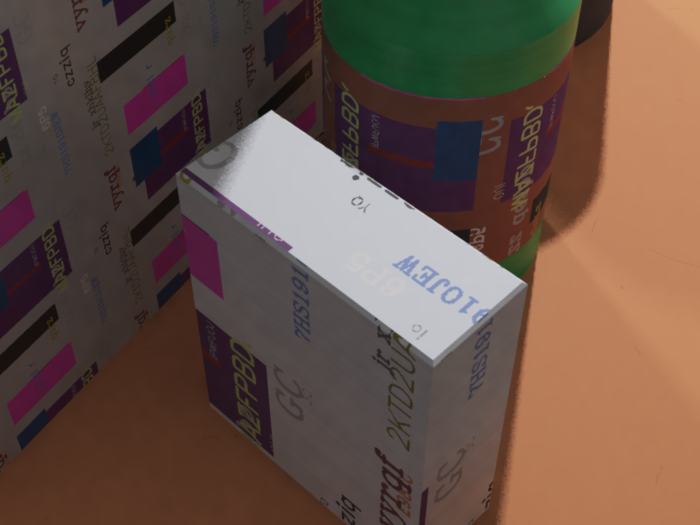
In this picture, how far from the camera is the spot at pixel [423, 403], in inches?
8.9 inches

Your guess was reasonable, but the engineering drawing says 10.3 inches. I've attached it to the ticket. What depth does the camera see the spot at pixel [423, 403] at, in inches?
10.3 inches

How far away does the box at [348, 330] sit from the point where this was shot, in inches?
10.5 inches

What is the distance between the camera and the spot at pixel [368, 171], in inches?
13.8 inches

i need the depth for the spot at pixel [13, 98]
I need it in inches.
11.1 inches

